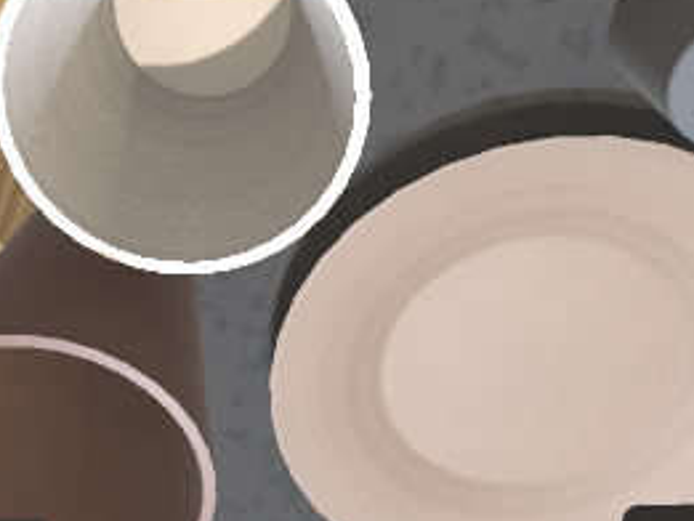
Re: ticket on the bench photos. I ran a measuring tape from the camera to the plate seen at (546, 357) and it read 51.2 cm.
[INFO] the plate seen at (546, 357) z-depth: 51.2 cm
